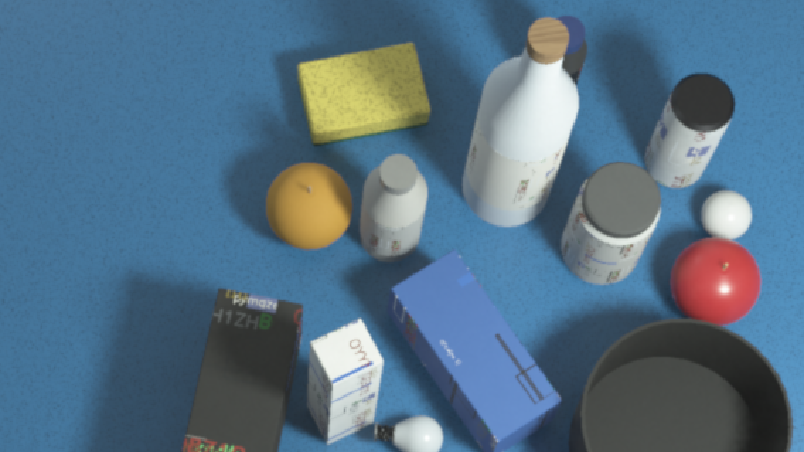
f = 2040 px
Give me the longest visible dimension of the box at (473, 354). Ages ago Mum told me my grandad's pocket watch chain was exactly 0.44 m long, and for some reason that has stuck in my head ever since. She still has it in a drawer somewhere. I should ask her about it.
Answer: Probably 0.16 m.
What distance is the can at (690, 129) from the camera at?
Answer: Roughly 1.67 m from the viewpoint.
